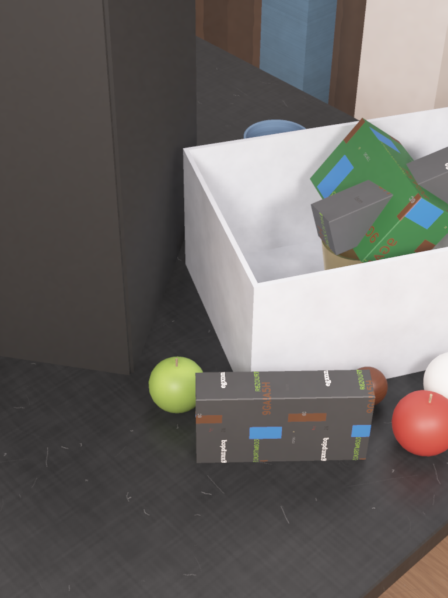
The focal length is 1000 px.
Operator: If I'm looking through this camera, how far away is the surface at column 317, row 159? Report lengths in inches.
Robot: approx. 47.7 inches
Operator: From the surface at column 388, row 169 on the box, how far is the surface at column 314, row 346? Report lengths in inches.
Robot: approx. 8.4 inches
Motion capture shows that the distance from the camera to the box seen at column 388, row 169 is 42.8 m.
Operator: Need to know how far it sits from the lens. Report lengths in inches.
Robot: Roughly 42.8 inches. The 42.8 m figure must have the wrong number or unit.
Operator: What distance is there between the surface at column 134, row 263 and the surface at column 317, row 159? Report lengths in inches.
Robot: approx. 11.6 inches
